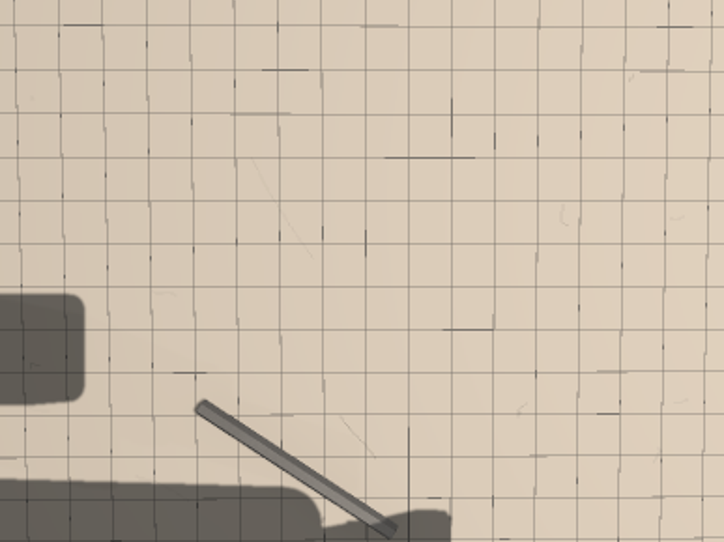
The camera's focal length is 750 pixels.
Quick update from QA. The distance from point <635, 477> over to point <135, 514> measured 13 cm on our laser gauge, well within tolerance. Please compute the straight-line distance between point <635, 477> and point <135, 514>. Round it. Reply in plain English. The direct distance between point <635, 477> and point <135, 514> works out to 13 cm.
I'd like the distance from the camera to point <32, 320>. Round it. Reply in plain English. The camera is separated from point <32, 320> by 19 cm.
